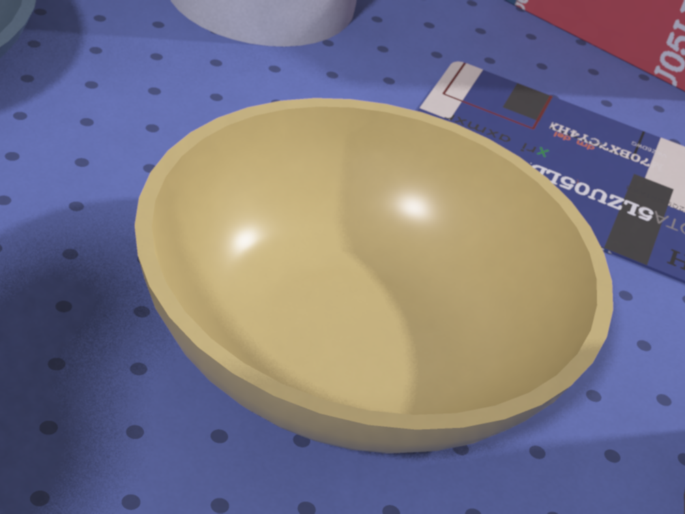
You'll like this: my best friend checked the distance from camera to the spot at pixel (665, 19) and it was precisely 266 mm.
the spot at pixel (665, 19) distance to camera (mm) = 266
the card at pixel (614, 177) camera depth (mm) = 241
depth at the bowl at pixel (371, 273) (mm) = 203
